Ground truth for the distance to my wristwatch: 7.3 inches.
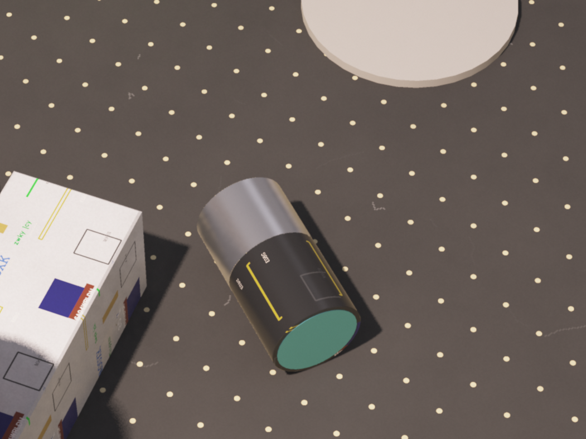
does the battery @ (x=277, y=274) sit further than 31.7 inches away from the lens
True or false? false
